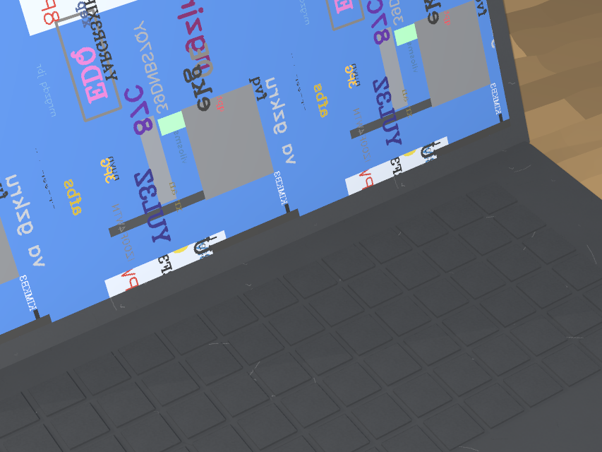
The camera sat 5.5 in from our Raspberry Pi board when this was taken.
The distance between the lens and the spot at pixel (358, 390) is 21.7 in.
